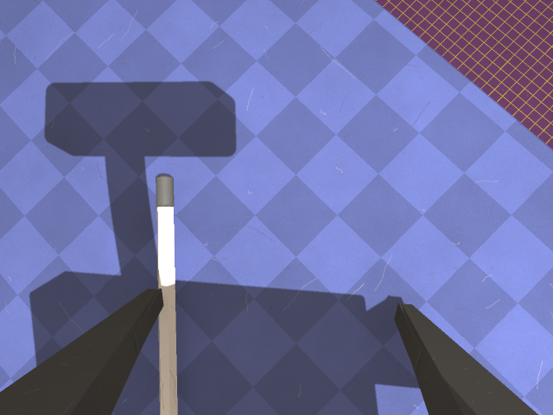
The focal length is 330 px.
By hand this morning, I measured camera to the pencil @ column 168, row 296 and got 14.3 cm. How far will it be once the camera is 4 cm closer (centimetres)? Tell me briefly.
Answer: Going by the figure you gave, it's 10.3 cm.
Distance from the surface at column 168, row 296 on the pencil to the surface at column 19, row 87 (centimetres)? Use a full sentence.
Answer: The 3D distance between the surface at column 168, row 296 on the pencil and the surface at column 19, row 87 comes to 13.2 cm.
